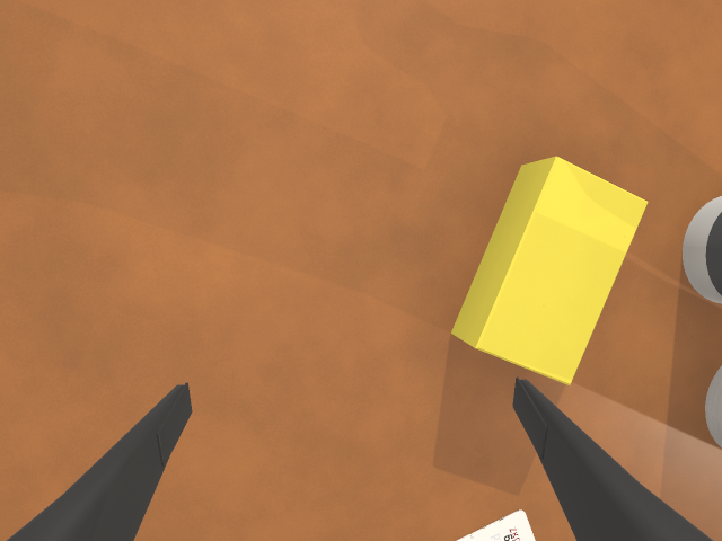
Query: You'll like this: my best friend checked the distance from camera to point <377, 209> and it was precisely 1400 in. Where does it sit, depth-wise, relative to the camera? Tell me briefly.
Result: I think there's been a mix-up: it looks like 9.3 in, not 1400 in.
